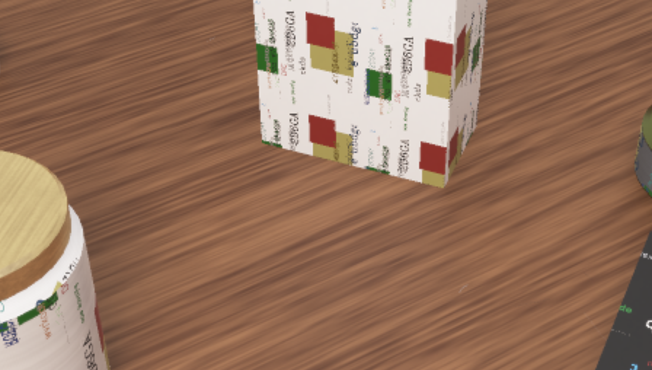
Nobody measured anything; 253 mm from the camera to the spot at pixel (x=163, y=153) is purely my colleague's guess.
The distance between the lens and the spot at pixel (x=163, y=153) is 679 mm.
